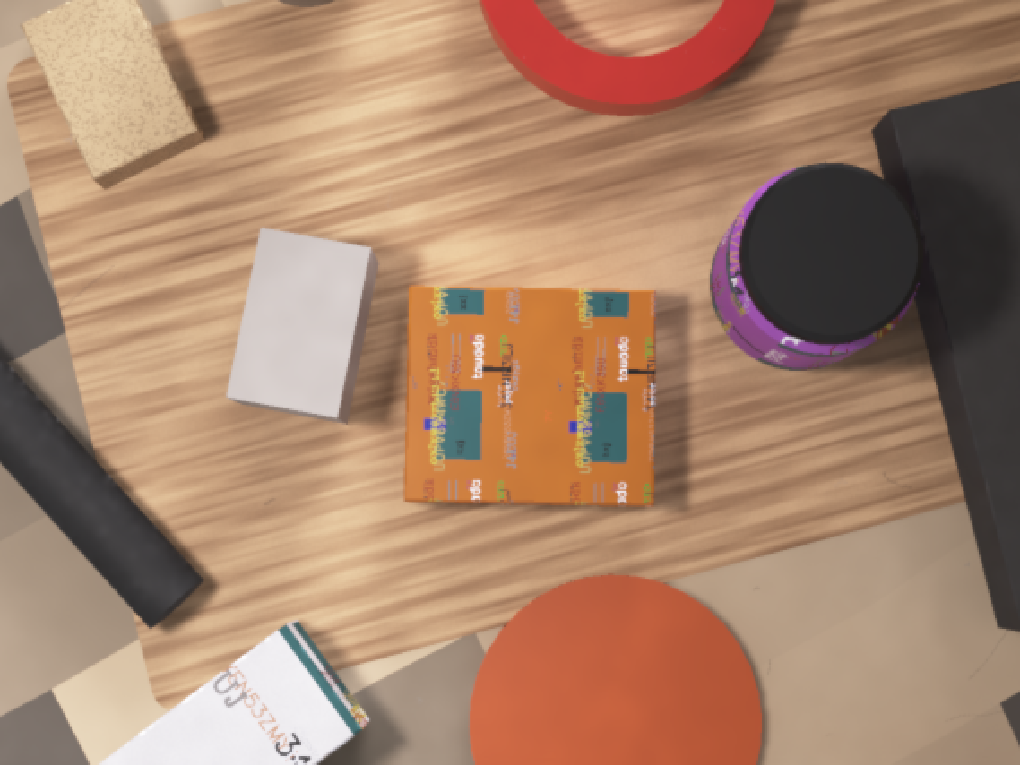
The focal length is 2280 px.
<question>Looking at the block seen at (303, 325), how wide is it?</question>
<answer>4.1 centimetres, roughly.</answer>
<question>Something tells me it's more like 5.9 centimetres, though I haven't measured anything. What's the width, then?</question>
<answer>Somewhere near 4.1 centimetres.</answer>
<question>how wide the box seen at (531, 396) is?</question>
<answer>8.5 centimetres wide.</answer>
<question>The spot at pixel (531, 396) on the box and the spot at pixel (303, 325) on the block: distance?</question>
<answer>Roughly 8.2 centimetres in a straight line.</answer>
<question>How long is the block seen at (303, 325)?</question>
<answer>Estimated 5.9 centimetres.</answer>
